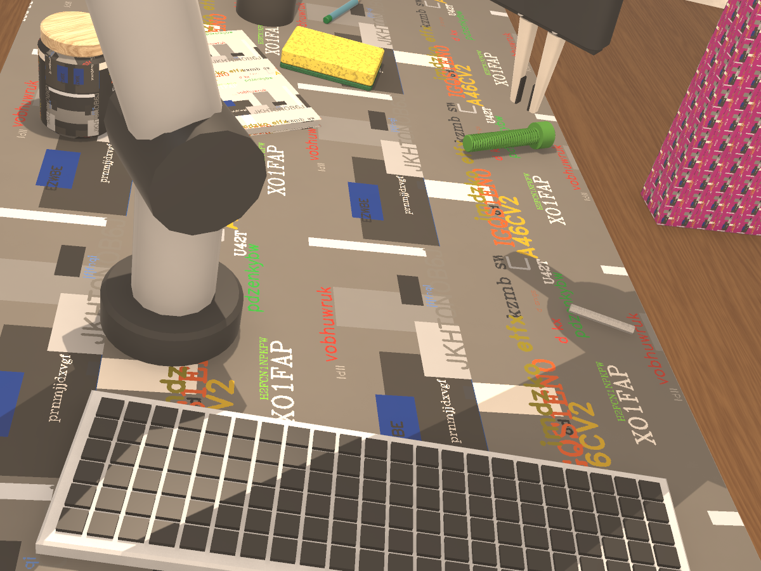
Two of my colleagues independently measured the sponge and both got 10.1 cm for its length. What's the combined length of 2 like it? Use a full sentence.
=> It works out to 20.2 cm.
